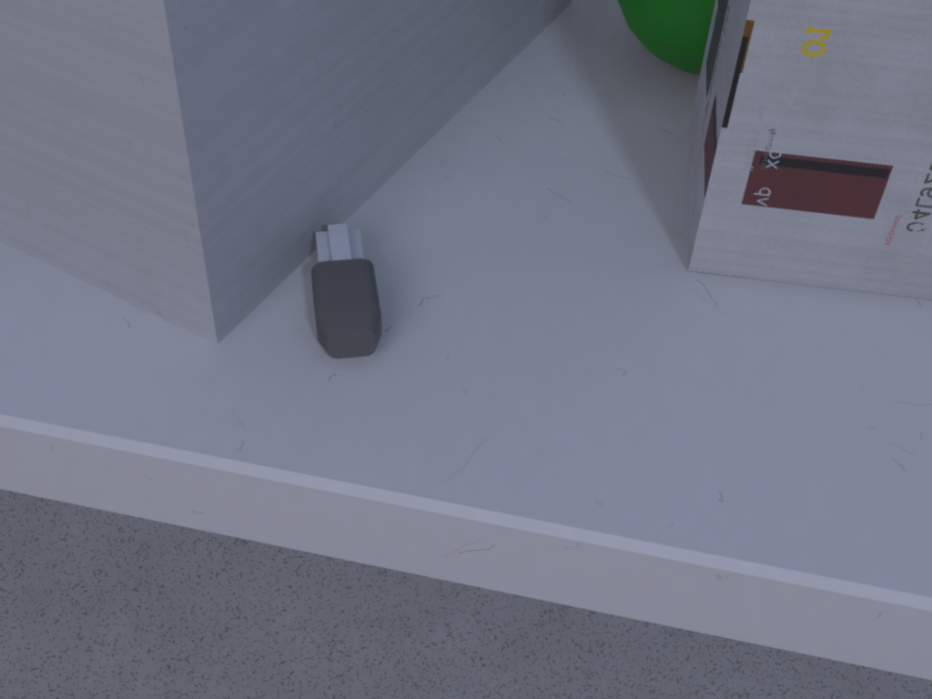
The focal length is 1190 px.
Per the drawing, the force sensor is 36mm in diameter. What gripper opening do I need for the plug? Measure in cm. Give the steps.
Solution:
Depth ~ 29.5 cm
Endpoints: (313, 294), (376, 287)
Size in the image = sqrt((376 - 313)**2 + (294 - 287)**2) = 63 px
Real size = depth * size in the image / focal length = 29.5 * 63 / 1190 = 1.6 cm
